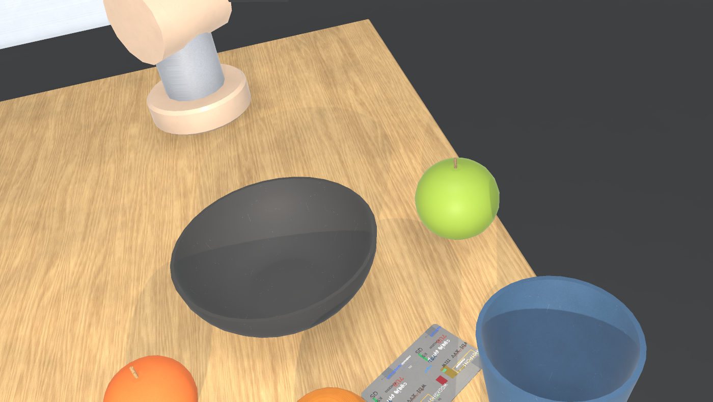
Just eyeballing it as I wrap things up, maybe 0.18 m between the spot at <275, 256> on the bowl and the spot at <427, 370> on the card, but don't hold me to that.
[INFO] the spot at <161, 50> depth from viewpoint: 0.7 m
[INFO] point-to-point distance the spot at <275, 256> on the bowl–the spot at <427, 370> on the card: 0.19 m
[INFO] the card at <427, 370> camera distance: 0.46 m
